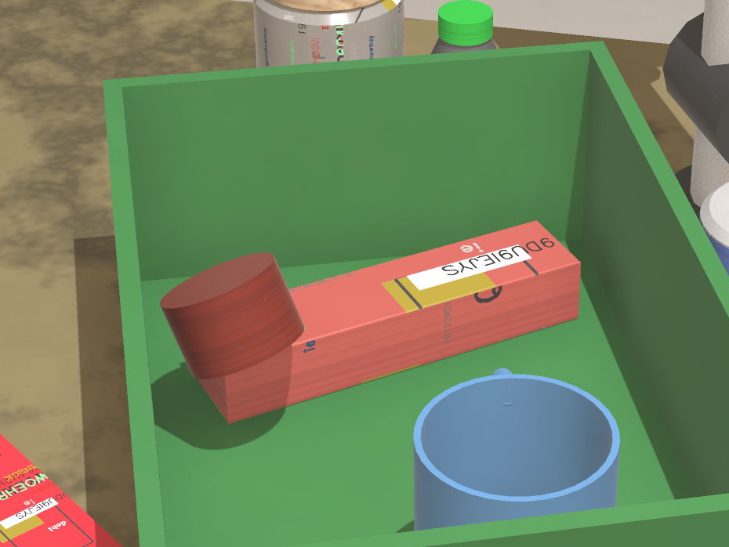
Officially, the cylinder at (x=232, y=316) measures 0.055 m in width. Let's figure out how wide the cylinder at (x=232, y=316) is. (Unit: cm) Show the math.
Actual size ≈ 5.5 cm (from the question)
So the width is 5.5 cm.
